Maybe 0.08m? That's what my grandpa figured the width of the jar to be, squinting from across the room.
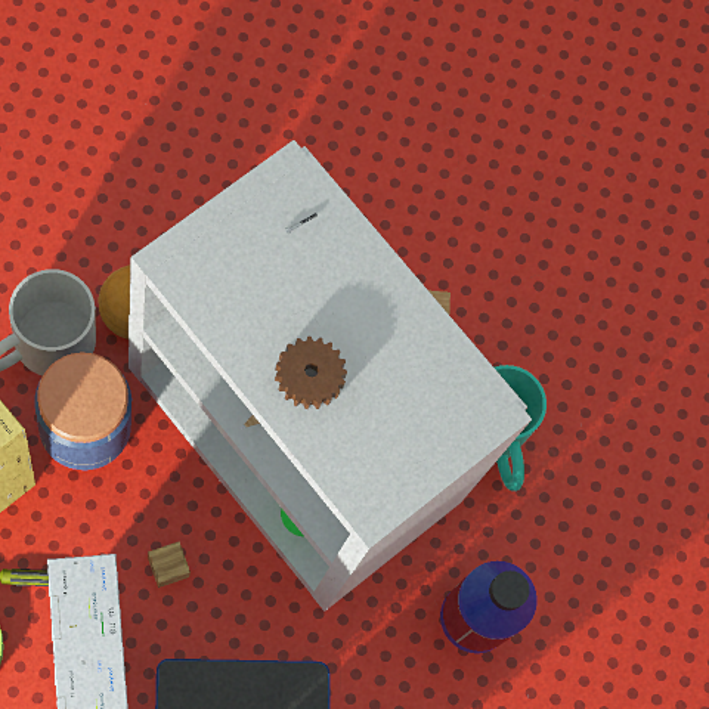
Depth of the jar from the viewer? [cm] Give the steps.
Actual size ≈ 7.8 cm
Edges: (36, 411), (130, 411)
Apparent size = 130 − 36 = 94 px
Focal length ≈ 1830 px
Distance = focal length × actual size / apparent size = 1830 × 7.8 / 94 = 151.9 cm
